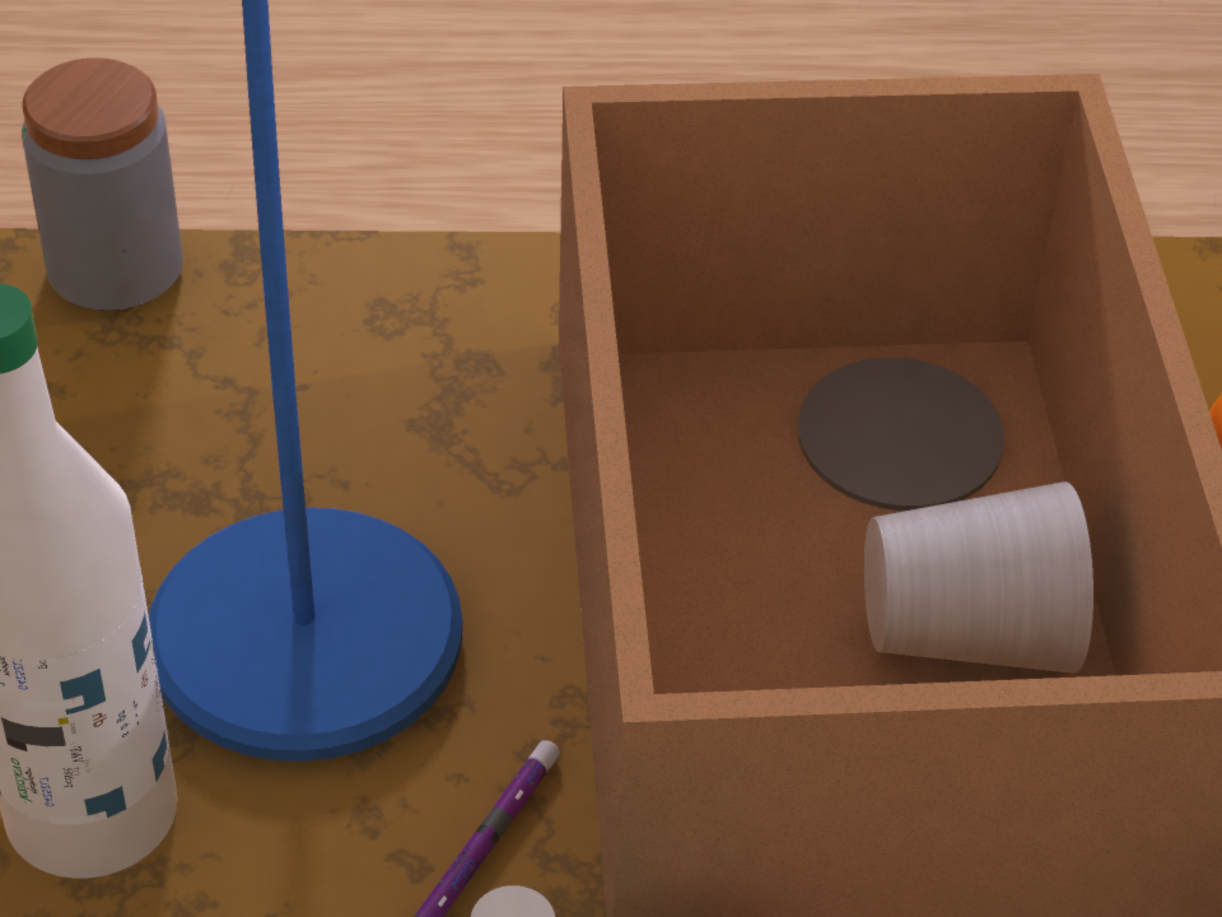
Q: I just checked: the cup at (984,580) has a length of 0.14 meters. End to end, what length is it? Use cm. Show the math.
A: Physical size ≈ 14.0 cm (your figure)
No estimate is needed, so the answer is 14.0 cm.
